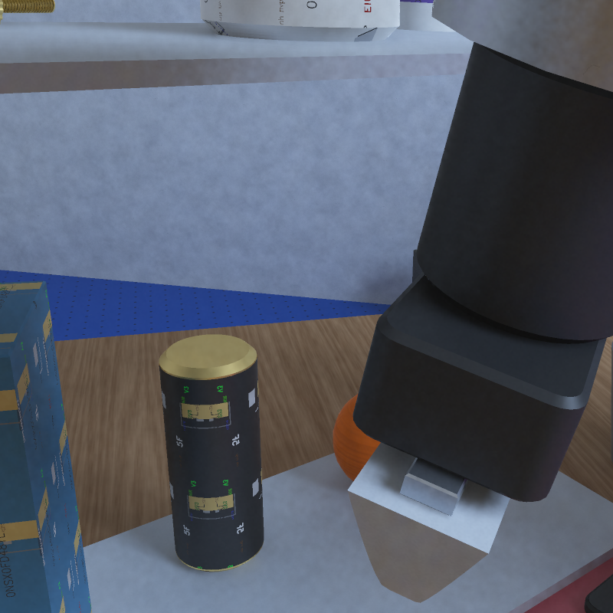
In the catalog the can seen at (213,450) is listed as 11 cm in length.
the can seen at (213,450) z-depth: 35.1 cm
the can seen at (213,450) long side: 11 cm
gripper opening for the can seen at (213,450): 4.1 cm
